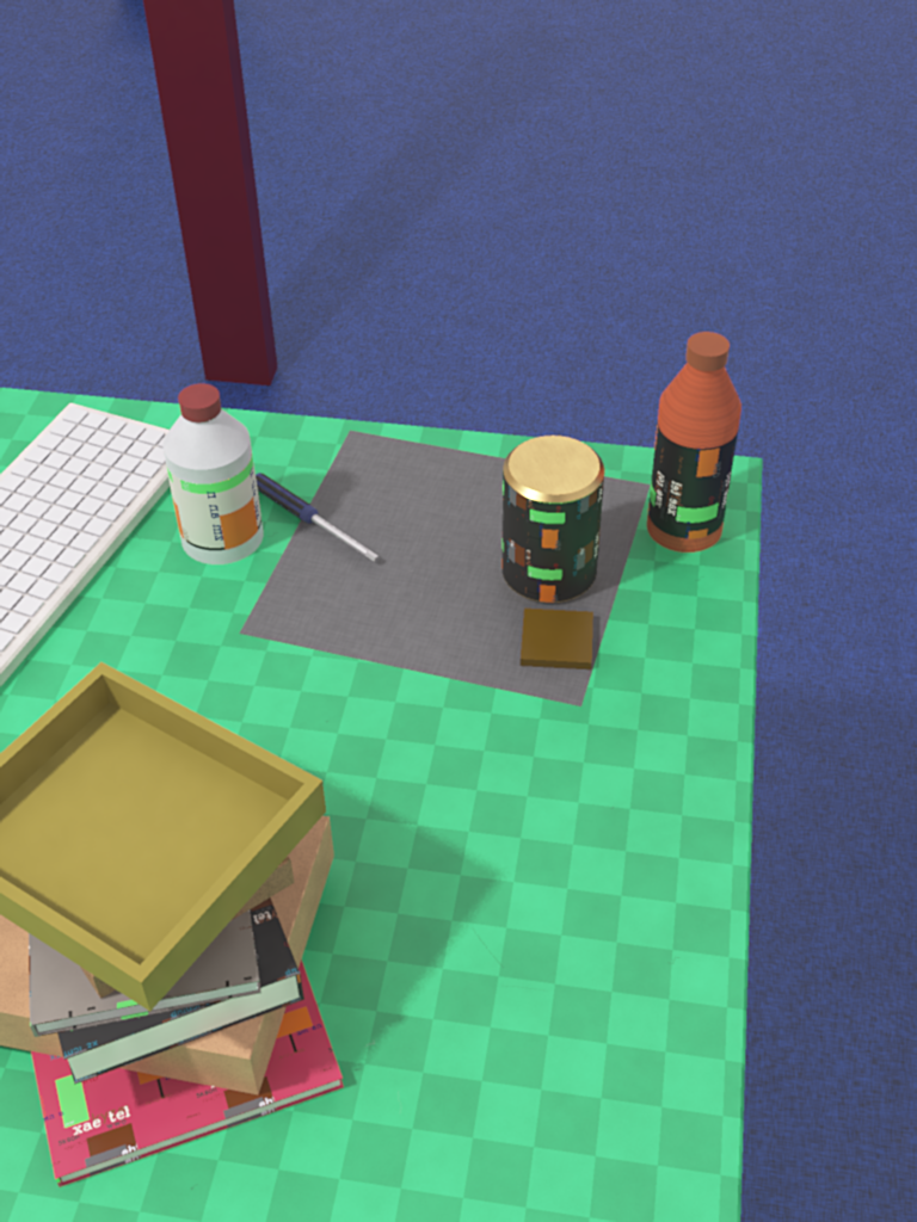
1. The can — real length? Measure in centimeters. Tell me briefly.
Looks like 13 cm.
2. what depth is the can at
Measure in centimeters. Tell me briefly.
107 cm, roughly.
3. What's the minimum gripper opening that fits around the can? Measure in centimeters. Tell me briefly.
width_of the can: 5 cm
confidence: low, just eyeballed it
Close to 7 cm.
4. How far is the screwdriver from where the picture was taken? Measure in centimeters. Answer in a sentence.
It's 120 cm away.
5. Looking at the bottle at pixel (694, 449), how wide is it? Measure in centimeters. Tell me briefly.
About 6 cm across.
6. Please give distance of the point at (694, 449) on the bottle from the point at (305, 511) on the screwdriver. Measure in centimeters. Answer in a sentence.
My estimate is 31 cm.
